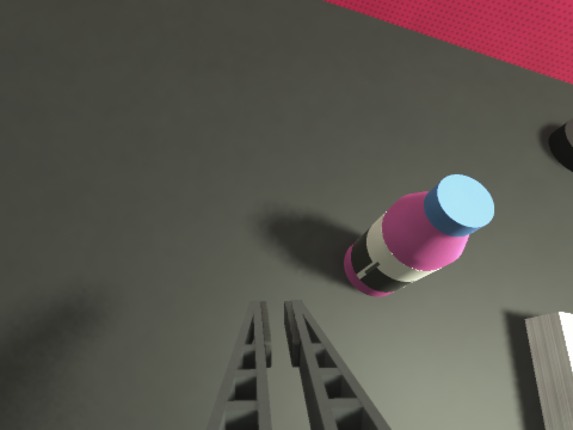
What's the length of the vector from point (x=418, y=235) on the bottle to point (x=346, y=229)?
10 centimeters
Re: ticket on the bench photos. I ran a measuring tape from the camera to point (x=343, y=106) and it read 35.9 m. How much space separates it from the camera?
It looks closer to 35.9 centimeters, so I'd double-check that 35.9 m.
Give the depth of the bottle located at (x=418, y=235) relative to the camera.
20.4 centimeters
